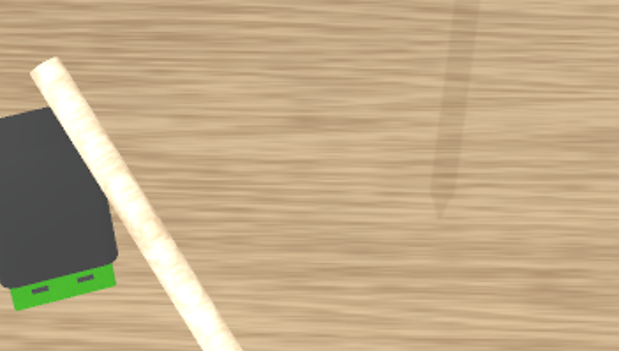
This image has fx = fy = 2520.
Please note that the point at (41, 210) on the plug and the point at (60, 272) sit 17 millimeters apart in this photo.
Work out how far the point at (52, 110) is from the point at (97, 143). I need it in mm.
15 millimeters
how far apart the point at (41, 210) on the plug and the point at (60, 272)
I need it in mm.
17 millimeters
